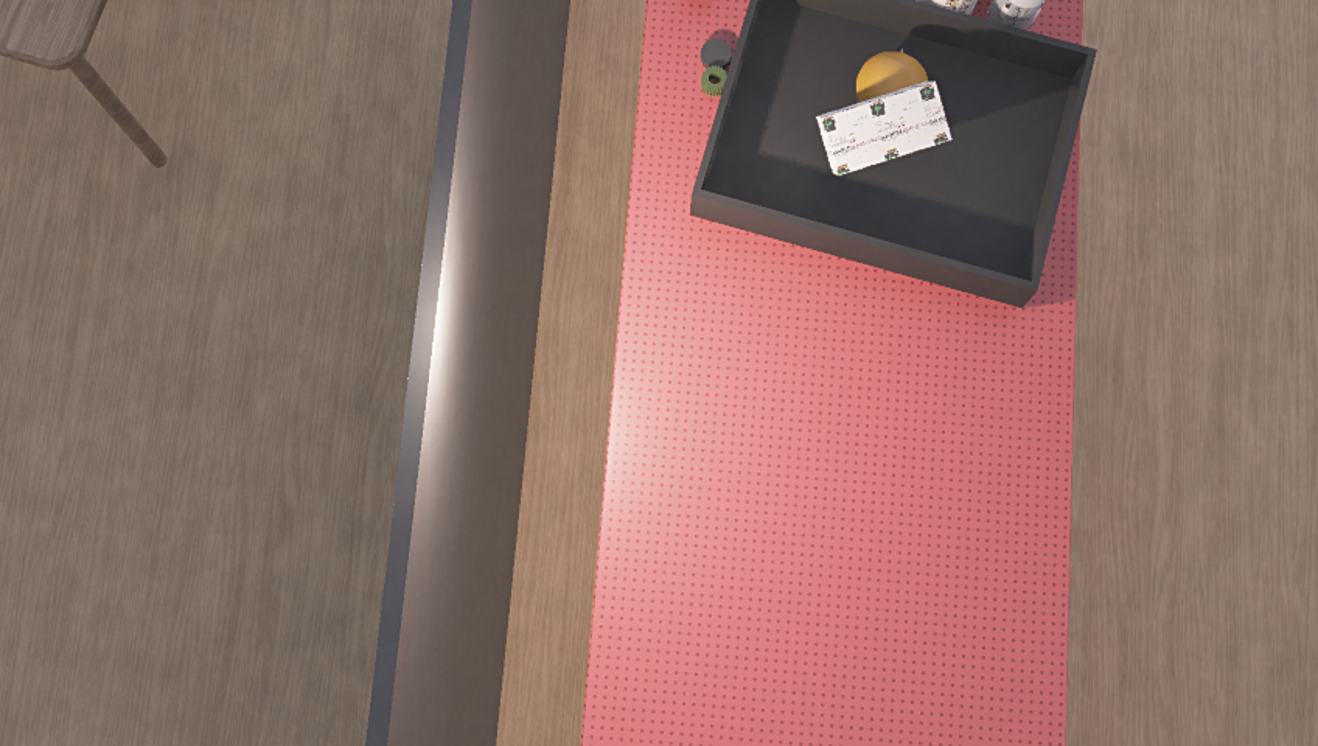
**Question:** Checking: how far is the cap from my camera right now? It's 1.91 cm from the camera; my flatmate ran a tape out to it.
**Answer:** About 1.91 meters, going by the photo. Is 1.91 cm a typo?

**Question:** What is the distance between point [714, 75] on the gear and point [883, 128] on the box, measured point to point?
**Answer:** approx. 0.24 meters

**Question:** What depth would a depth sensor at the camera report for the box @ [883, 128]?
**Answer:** approx. 1.77 meters

